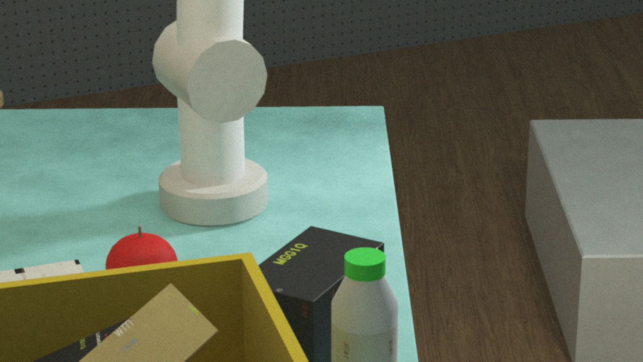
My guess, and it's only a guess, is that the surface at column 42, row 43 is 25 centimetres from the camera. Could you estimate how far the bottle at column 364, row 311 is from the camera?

109.3 centimetres

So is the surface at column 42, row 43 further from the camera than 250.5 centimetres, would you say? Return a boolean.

True

